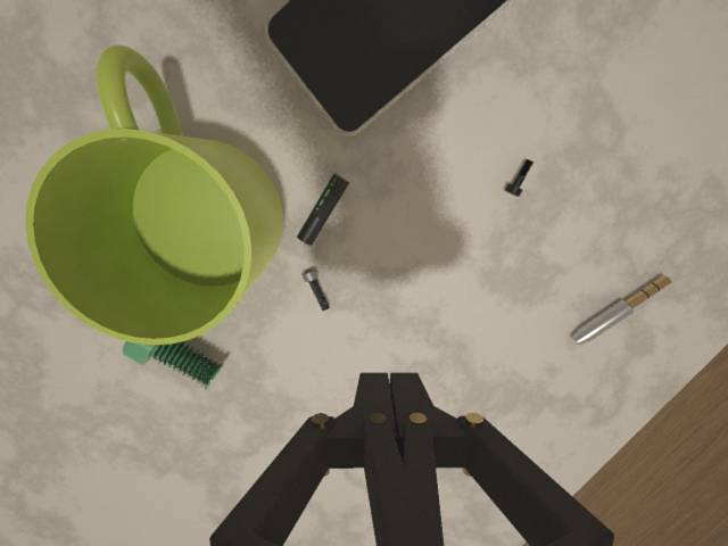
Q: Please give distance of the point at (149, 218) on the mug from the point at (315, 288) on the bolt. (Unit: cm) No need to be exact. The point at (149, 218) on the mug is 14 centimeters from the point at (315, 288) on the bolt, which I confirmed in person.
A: 14 centimeters
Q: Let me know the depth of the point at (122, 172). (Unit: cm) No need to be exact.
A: 27 centimeters
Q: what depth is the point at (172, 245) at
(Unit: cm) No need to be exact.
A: 31 centimeters
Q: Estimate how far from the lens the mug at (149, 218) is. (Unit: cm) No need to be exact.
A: 31 centimeters
